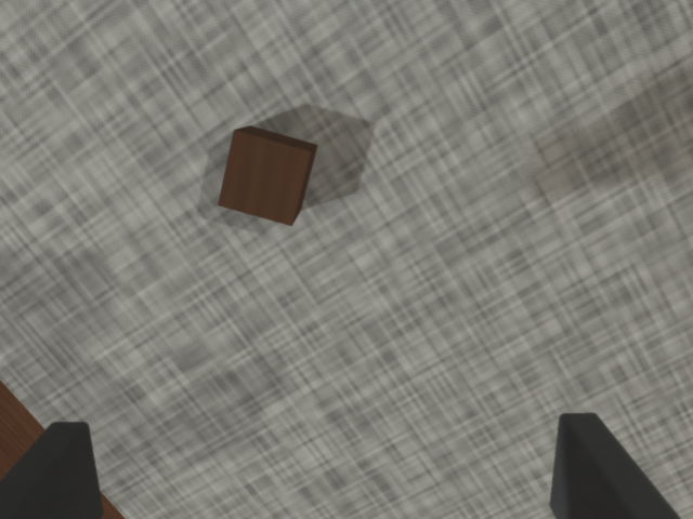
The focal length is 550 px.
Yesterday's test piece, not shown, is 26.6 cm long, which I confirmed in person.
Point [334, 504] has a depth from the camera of 25.6 cm.
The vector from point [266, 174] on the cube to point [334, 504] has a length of 16.2 cm.
